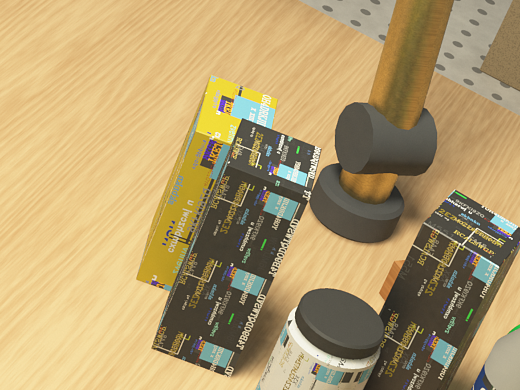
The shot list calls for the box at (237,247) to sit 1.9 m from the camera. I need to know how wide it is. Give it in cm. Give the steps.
Distance from the camera ≈ 170.3 cm
Edge pixels: (195, 231), (279, 266)
Apparent size = √((279 − 195)² + (266 − 231)²) = 91 px
Focal length ≈ 2150 px
Real size = distance from the camera × apparent size / focal length = 170.3 × 91 / 2150 = 7.2 cm
